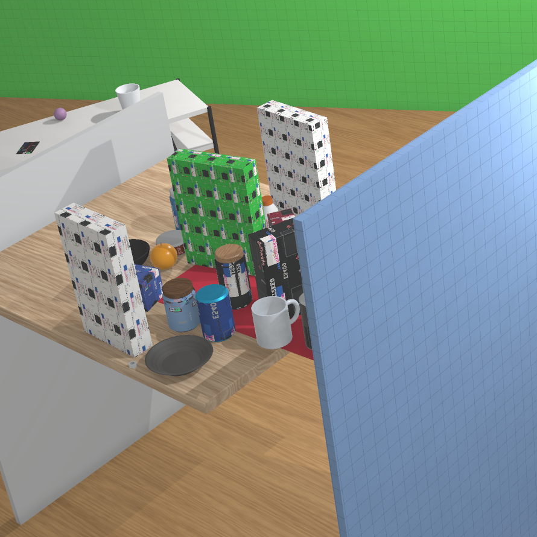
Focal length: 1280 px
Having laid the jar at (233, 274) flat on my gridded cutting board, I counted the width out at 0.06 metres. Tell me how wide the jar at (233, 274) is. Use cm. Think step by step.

Actual size ≈ 6.0 cm (as stated)
Answer: 6.0 cm
